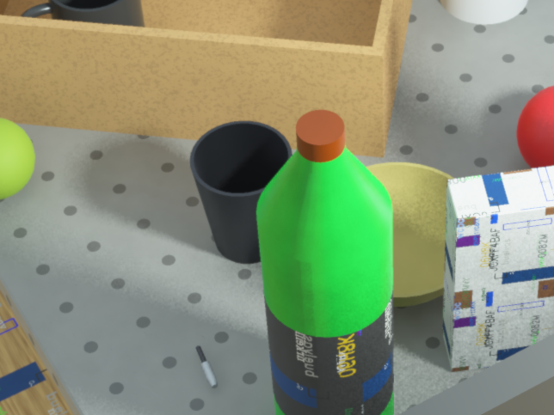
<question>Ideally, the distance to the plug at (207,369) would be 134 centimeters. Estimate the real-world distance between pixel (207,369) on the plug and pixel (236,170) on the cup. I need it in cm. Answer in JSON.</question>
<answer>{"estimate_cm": 17.1}</answer>
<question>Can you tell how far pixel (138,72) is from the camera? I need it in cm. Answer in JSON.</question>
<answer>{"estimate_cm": 143.7}</answer>
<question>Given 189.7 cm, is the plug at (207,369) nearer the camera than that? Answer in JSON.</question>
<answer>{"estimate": true}</answer>
